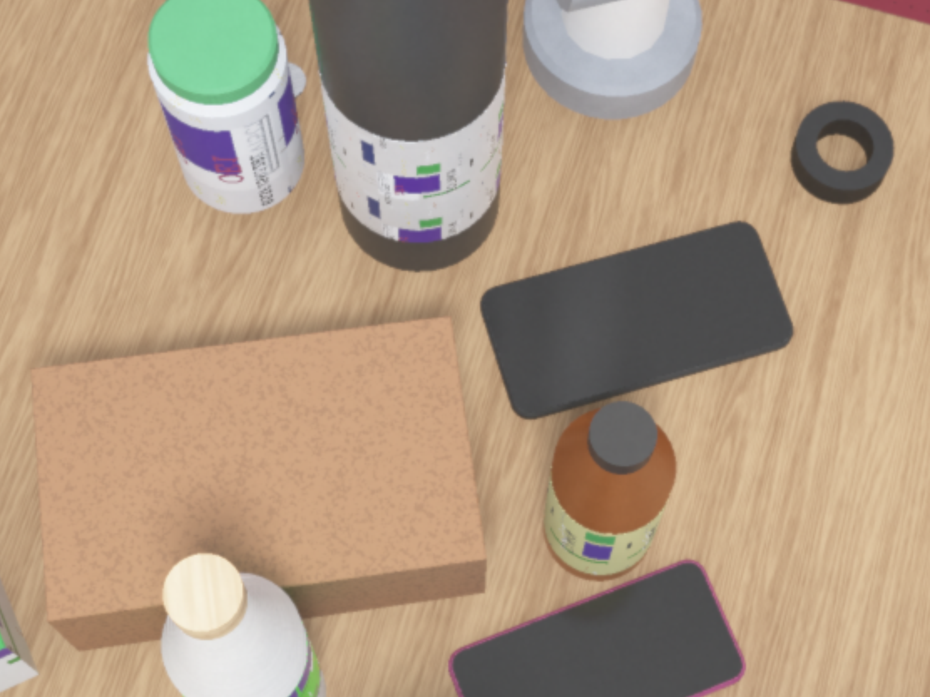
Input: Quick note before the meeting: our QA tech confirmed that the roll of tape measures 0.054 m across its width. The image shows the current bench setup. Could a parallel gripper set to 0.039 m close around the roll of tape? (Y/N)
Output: N.
